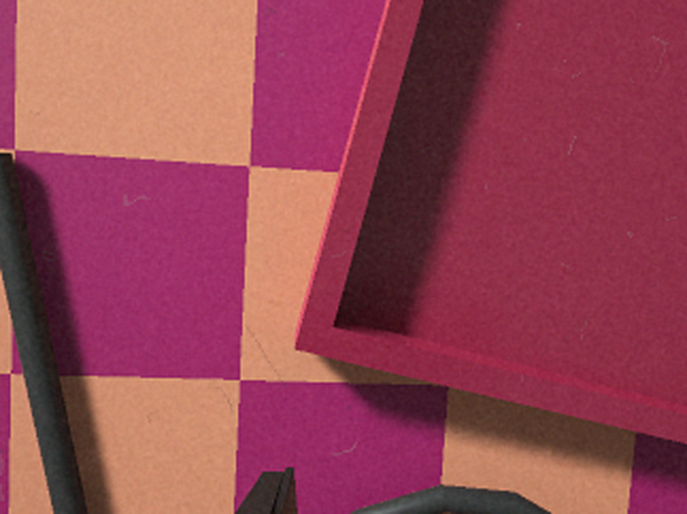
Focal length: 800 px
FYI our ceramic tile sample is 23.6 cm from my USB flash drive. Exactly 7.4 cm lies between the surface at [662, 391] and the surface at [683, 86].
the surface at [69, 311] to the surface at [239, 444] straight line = 4.8 cm
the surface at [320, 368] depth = 18.7 cm
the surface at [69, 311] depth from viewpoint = 18.2 cm
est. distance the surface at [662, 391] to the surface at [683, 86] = 7.4 cm
